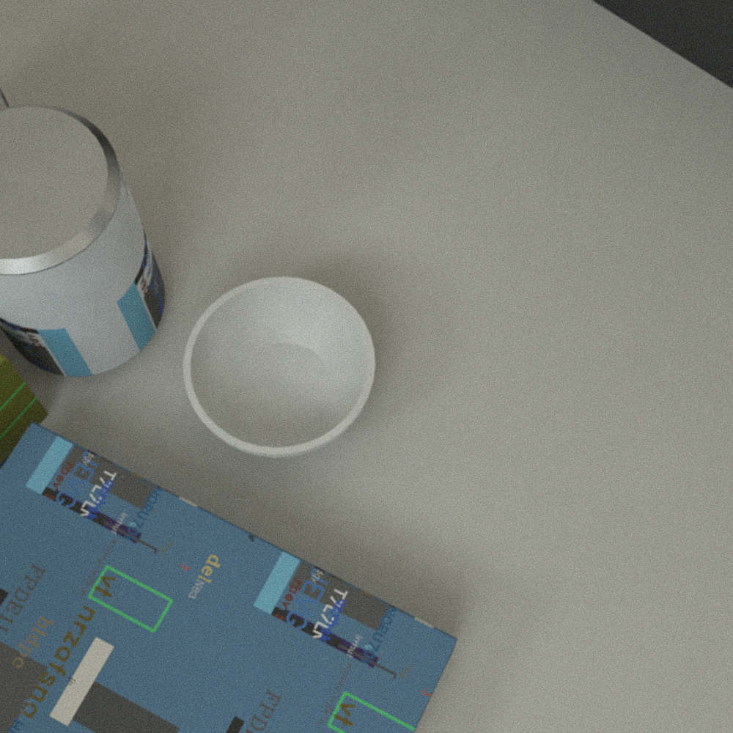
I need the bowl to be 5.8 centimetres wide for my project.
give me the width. 8.1 centimetres
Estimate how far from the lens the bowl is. 52.8 centimetres
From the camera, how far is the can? 43.4 centimetres
